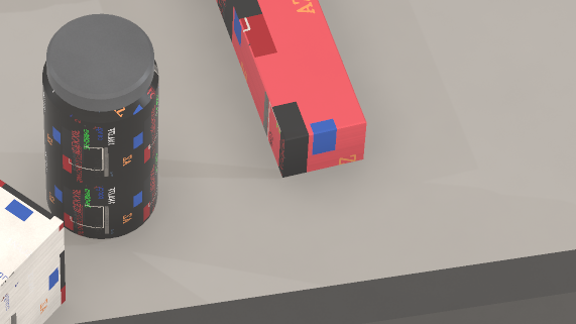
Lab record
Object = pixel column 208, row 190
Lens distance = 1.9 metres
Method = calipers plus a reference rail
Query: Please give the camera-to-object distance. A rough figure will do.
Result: That's given as 1.9 metres.
